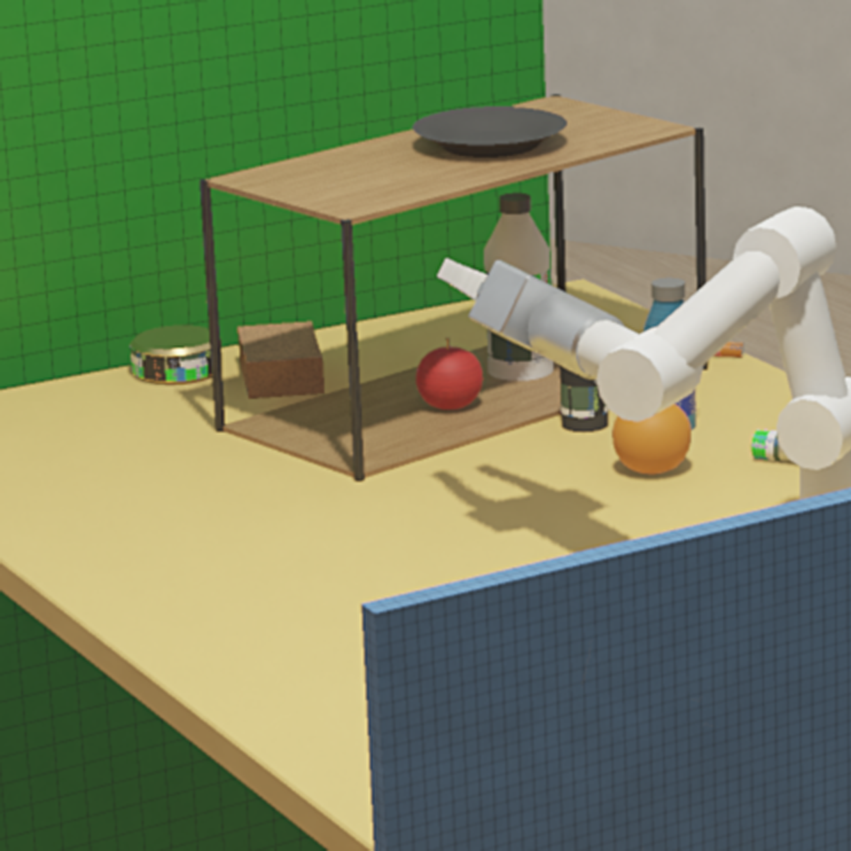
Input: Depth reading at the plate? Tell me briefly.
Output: The depth is 333 cm.
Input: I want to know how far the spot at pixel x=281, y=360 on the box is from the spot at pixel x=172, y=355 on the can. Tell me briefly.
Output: Approximately 11 cm.
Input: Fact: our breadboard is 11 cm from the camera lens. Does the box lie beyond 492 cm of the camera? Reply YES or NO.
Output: NO.
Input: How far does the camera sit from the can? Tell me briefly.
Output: Approximately 338 cm.
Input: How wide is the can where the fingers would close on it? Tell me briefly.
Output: I'd put it at 7 cm.
